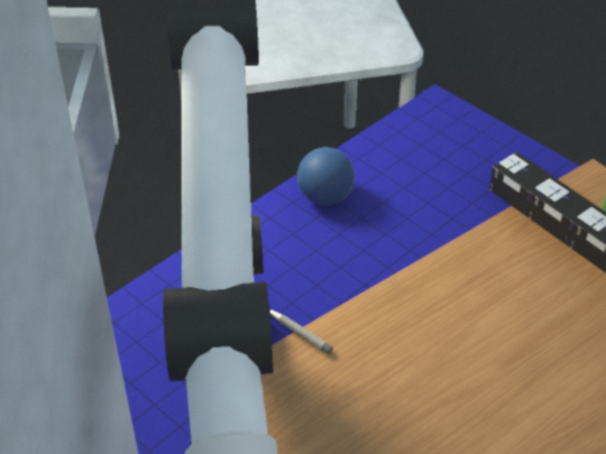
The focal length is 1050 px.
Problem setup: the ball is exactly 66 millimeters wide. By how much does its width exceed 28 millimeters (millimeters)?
38 millimeters
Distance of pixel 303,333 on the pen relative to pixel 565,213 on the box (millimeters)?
342 millimeters
